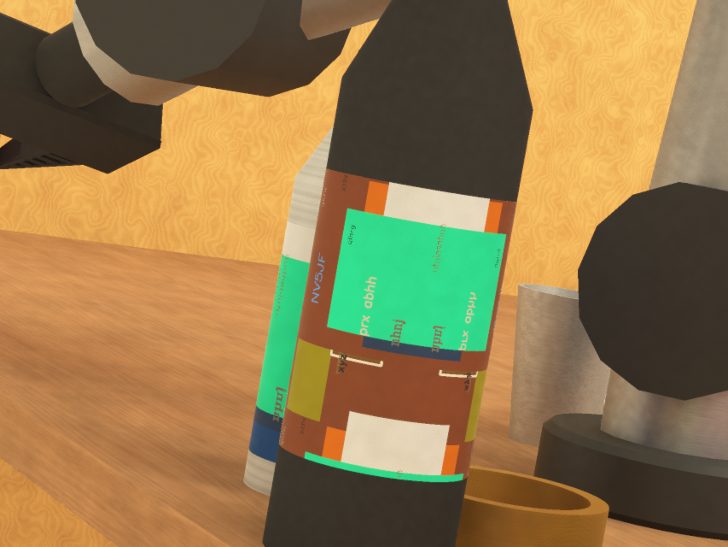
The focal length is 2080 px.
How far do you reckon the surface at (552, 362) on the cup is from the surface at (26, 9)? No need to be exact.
~93 cm
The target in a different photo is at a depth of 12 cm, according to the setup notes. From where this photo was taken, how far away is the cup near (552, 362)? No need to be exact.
~119 cm
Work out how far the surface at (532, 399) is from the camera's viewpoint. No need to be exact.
~120 cm
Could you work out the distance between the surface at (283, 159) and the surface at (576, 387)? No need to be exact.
~96 cm
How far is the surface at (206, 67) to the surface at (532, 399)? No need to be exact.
~32 cm
